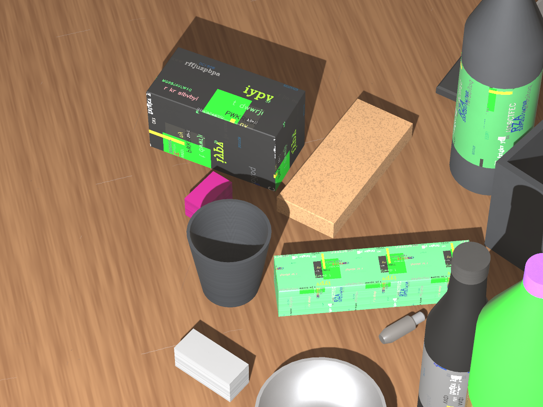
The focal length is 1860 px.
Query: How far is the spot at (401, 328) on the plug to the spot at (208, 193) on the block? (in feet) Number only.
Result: 0.8
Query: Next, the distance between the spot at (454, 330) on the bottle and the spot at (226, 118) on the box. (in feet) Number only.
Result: 1.2
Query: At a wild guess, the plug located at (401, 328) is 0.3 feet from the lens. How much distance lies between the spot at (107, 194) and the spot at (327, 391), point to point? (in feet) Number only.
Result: 1
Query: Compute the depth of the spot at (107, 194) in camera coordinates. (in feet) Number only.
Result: 5.9
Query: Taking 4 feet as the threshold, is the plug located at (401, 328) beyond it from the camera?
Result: yep
